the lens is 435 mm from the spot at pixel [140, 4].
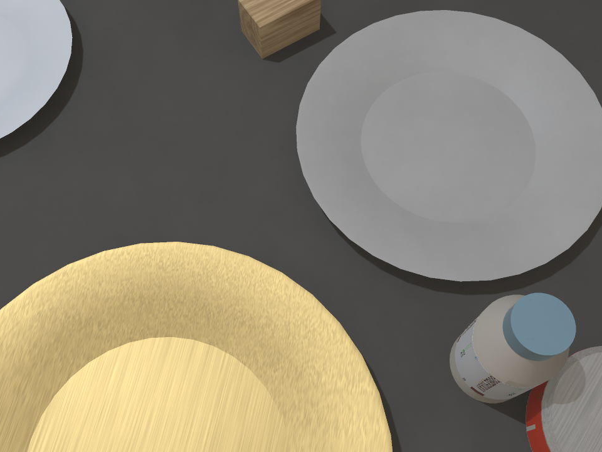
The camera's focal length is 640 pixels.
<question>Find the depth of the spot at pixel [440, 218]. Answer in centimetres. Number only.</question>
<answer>36.8</answer>
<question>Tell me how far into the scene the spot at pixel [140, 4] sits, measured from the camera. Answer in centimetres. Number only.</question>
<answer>43.5</answer>
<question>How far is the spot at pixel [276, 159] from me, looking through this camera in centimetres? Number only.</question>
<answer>38.7</answer>
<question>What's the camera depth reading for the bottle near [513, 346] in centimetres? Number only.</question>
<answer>26.8</answer>
